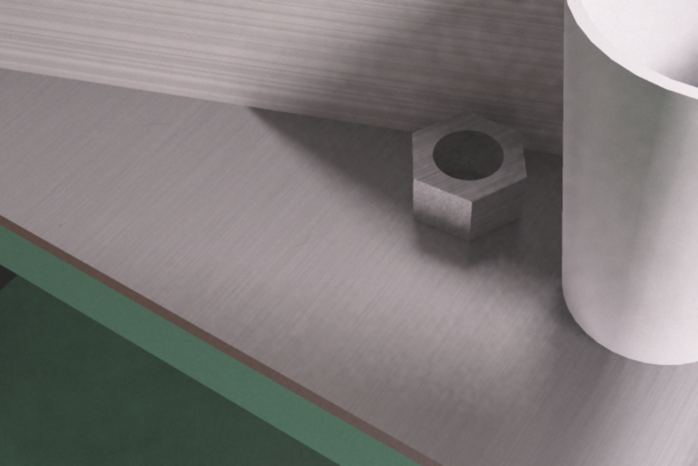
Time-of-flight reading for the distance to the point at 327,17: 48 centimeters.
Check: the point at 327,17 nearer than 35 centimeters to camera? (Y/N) N
